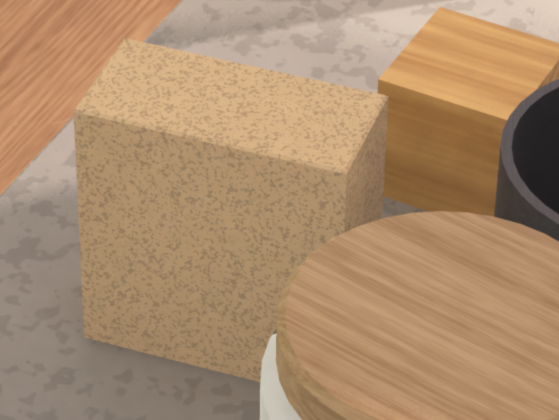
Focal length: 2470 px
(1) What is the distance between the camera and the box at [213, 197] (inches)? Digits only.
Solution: 27.1
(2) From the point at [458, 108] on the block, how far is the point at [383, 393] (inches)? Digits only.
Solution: 8.6
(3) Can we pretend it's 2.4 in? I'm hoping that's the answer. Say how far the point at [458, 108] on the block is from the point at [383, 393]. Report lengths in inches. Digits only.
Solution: 8.6
